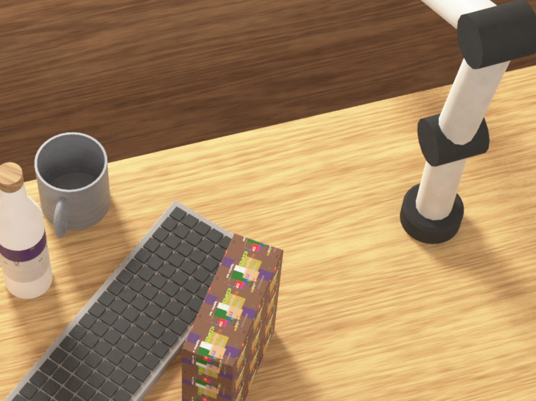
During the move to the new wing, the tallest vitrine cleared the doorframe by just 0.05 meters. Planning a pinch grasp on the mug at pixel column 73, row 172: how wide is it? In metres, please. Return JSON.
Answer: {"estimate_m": 0.09}
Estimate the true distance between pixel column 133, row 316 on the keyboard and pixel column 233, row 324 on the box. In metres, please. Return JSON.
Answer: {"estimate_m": 0.23}
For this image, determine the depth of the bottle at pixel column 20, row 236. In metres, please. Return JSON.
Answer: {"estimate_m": 1.57}
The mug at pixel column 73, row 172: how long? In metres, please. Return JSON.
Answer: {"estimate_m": 0.12}
